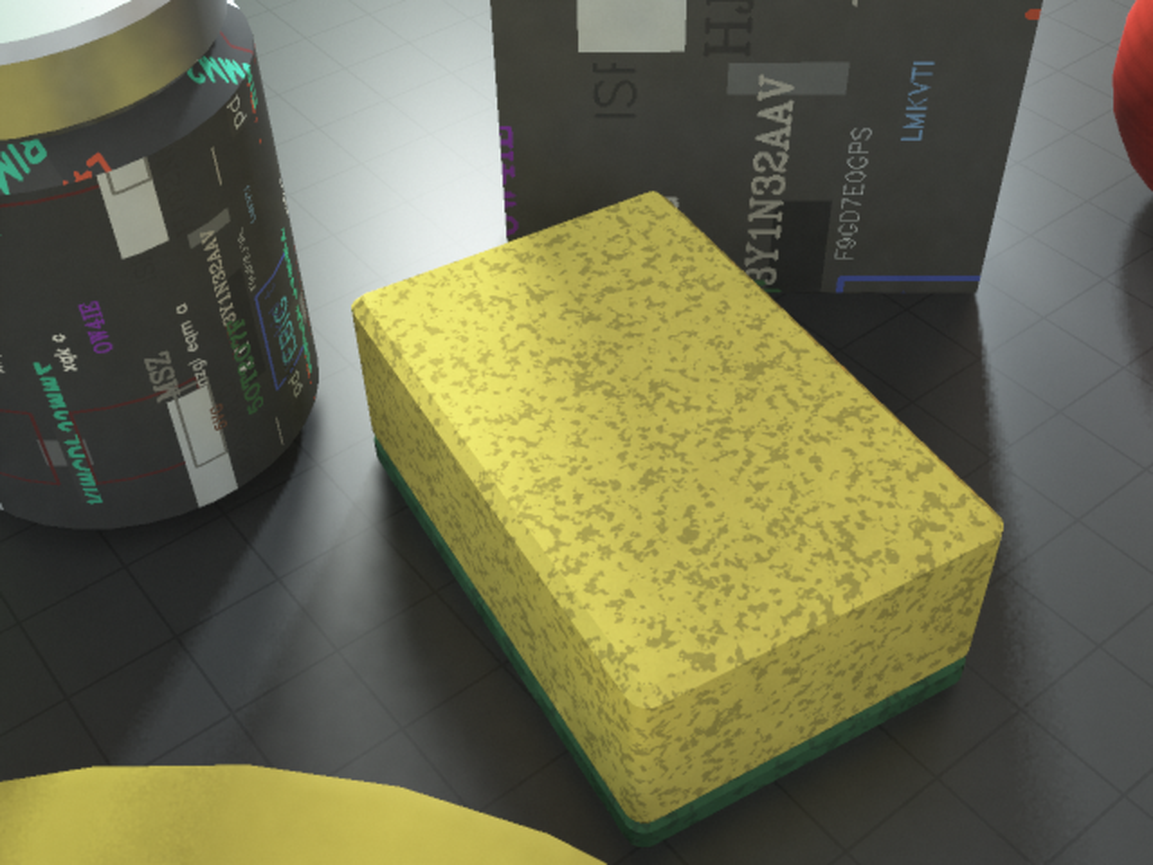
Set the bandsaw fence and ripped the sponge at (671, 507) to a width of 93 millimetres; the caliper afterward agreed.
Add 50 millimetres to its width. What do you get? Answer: 143 millimetres
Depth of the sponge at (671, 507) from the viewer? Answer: ~268 millimetres
